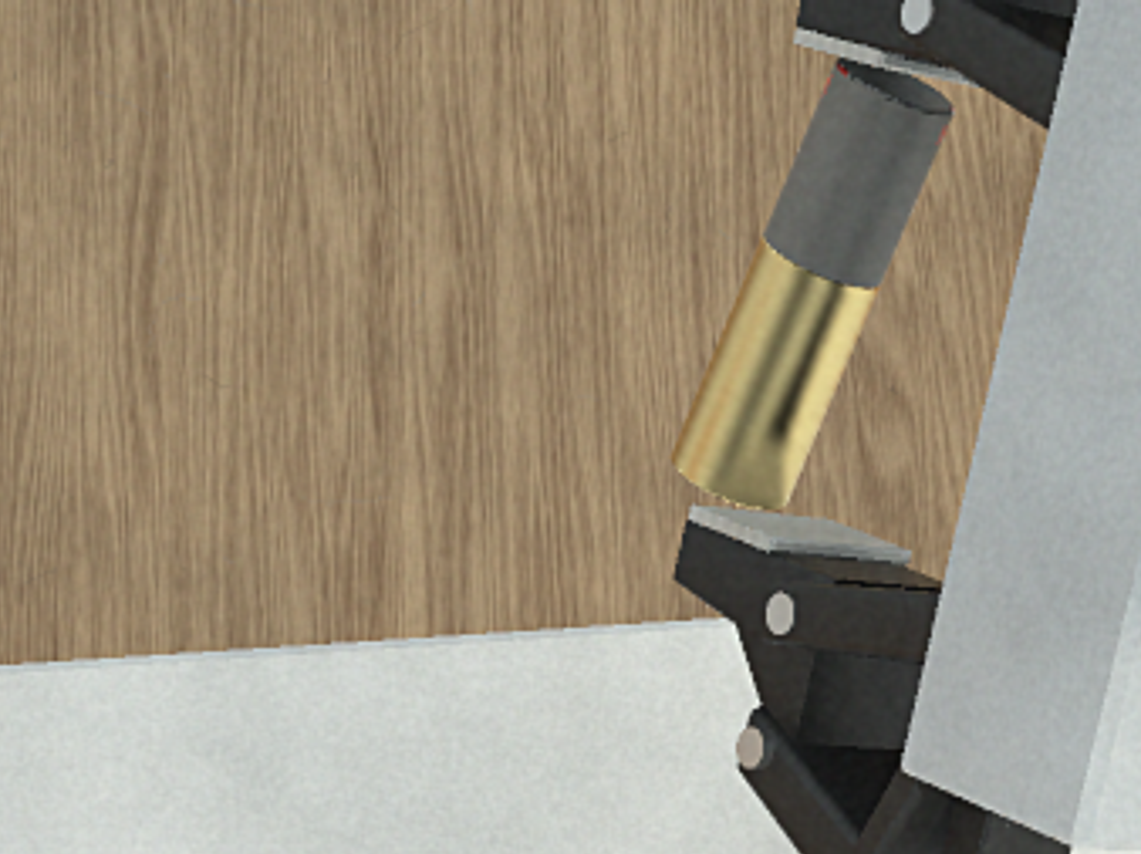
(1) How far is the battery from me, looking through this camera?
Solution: approximately 49.5 cm
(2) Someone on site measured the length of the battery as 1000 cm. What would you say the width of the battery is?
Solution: approximately 1.4 cm
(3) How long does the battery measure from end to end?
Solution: Roughly 5.2 cm. The 1000 cm figure must have the wrong number or unit.
